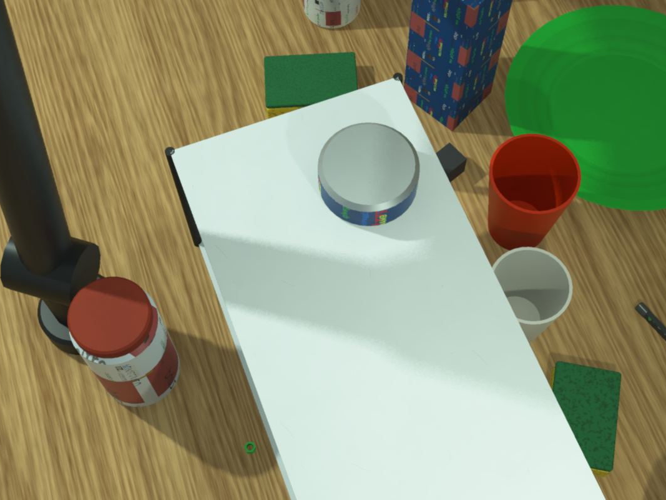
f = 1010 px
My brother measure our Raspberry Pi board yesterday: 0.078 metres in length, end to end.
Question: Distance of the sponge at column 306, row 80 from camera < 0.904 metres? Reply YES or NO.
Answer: NO

